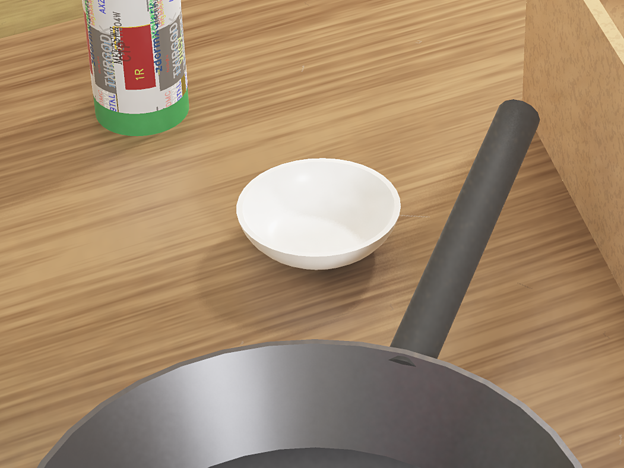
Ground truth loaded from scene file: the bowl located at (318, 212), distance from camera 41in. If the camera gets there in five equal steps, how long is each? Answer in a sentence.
Going by the figure you gave, it's 8.2in.
